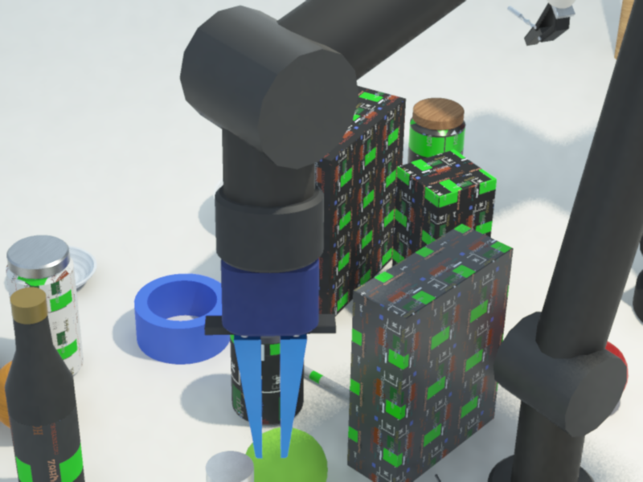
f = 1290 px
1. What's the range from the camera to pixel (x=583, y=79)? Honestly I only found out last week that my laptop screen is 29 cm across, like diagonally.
200.5 cm.
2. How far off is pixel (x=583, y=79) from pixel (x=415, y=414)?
96.6 cm.
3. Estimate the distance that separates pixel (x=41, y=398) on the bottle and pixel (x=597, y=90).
114.3 cm.
